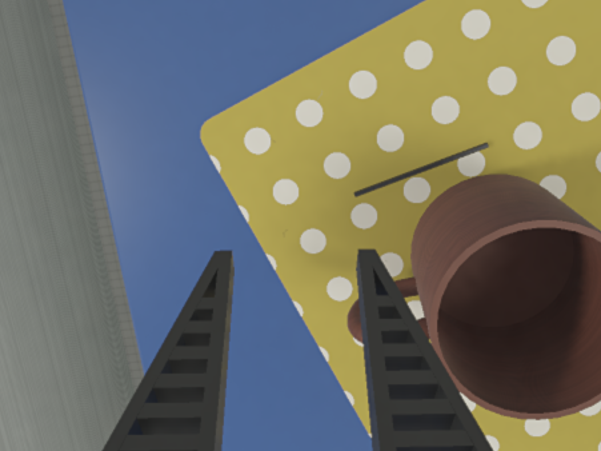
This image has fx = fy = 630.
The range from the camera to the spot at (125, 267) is 36.1 cm.
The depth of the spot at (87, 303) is 104.8 cm.
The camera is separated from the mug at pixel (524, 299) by 34.3 cm.
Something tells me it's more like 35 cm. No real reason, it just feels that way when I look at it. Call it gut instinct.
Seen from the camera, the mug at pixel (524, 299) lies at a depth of 34.3 cm.
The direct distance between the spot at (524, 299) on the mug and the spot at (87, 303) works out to 85.4 cm.
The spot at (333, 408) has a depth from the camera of 37.7 cm.
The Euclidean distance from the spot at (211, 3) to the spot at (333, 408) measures 23.8 cm.
